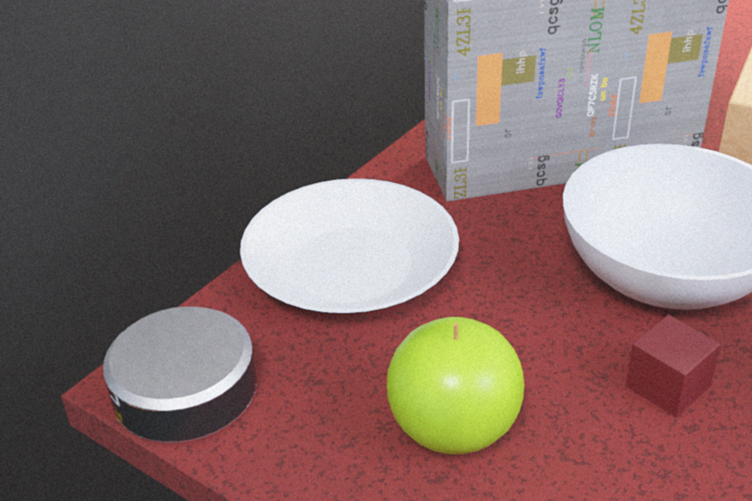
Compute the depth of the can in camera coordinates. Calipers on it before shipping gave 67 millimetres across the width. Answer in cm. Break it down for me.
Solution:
Physical span ≈ 6.7 cm (given)
Edges: (109, 392), (252, 356)
Span in the image = √((252 − 109)² + (392 − 356)²) = 147 px
Focal length ≈ 1000 px
Distance from the camera = focal length × physical span ÷ span in the image = 1000 × 6.7 ÷ 147 = 45.6 cm
